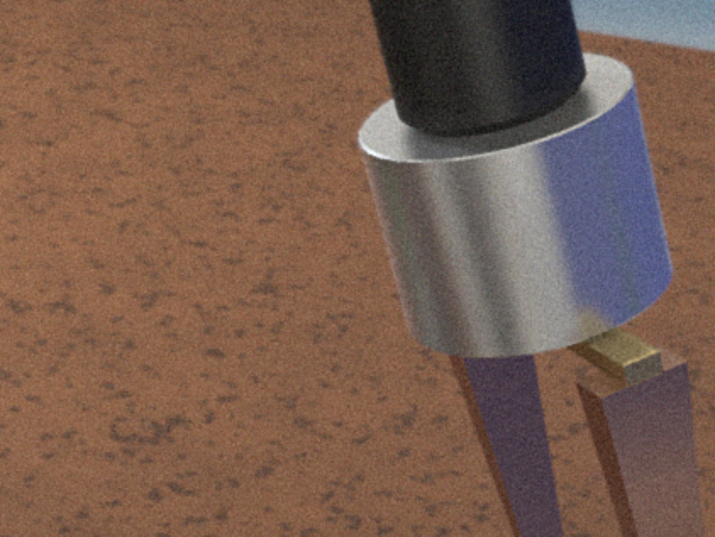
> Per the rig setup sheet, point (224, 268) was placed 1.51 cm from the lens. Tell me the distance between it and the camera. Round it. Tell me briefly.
It looks closer to 1.51 metres, so I'd double-check that 1.51 cm.
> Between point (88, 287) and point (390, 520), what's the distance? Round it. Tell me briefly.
Around 0.33 metres, point to point.
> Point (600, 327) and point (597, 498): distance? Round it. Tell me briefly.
Close to 0.75 metres.
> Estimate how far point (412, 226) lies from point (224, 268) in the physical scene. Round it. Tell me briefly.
It comes to 1 metre.
